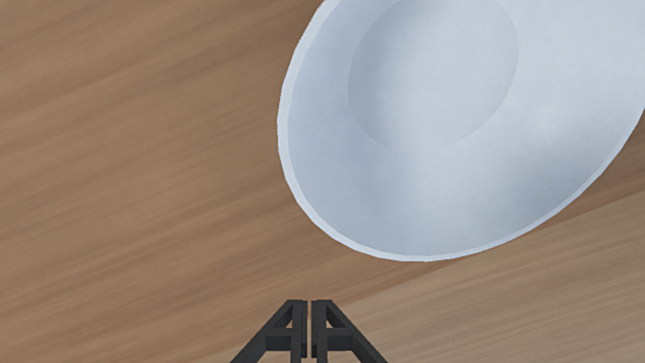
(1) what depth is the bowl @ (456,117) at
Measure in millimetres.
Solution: 192
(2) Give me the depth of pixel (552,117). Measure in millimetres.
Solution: 185
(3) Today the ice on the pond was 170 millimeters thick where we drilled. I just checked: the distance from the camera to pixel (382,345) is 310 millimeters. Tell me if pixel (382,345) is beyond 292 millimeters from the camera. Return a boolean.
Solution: true
